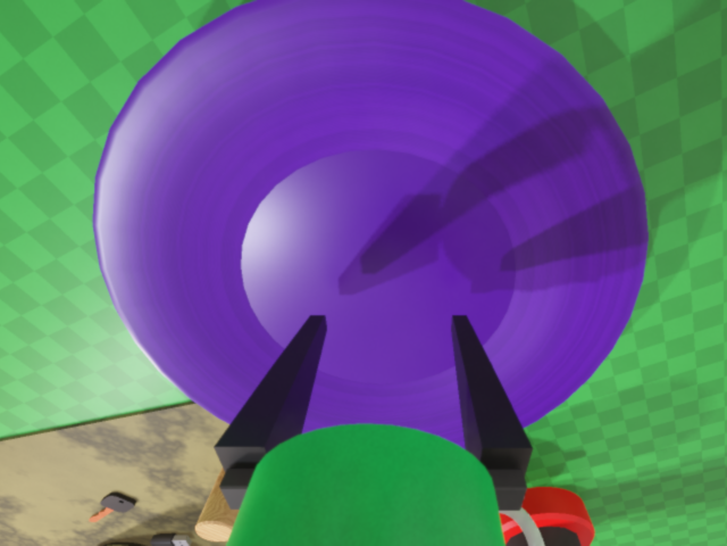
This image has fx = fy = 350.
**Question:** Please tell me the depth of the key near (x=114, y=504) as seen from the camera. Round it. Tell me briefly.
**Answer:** That's 12 inches.

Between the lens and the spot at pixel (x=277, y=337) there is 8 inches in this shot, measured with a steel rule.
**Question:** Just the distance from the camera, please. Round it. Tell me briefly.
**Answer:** That's 8 inches.

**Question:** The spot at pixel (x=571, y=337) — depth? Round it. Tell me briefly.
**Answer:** It's 7 inches away.

